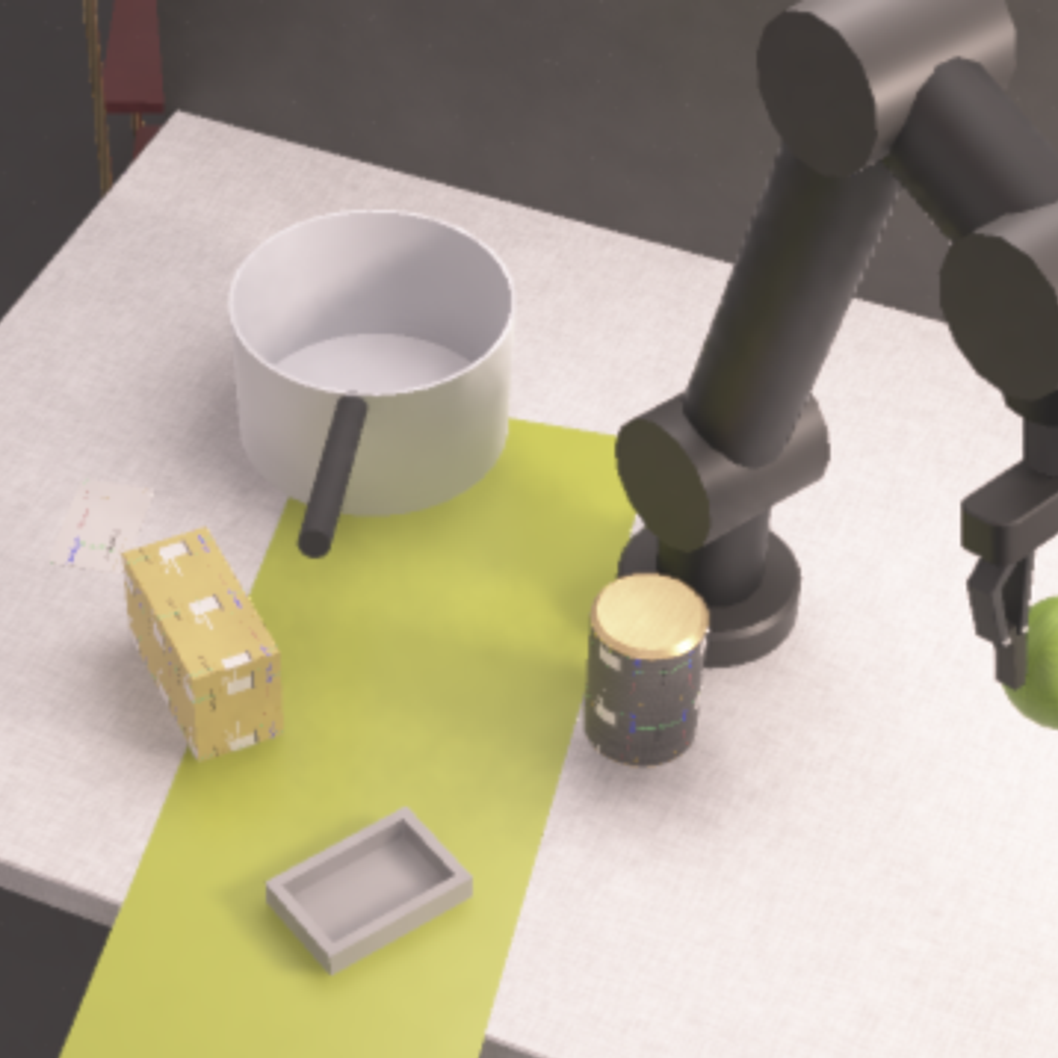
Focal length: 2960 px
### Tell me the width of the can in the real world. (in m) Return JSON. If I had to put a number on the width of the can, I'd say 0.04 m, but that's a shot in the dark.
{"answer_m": 0.07}

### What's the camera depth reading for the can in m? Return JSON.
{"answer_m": 1.84}

